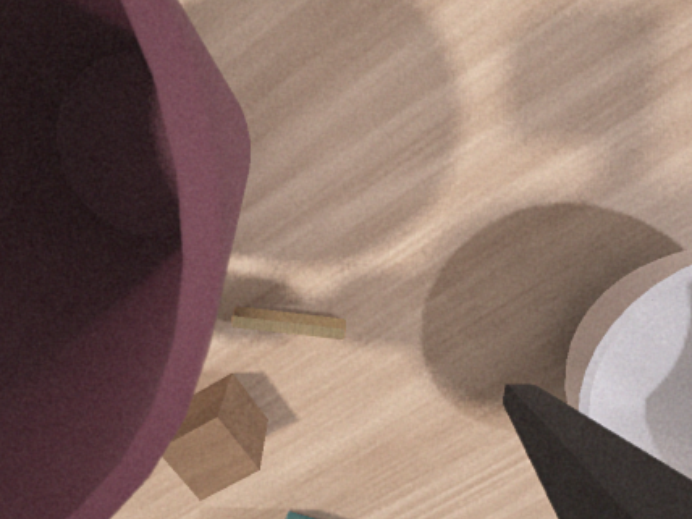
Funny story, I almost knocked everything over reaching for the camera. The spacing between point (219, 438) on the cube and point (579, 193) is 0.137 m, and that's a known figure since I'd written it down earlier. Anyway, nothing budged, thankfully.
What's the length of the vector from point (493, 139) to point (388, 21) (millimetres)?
47 mm

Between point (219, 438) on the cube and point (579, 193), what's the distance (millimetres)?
137 mm

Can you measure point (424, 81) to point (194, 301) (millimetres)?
110 mm

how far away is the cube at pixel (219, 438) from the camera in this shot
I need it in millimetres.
128 mm

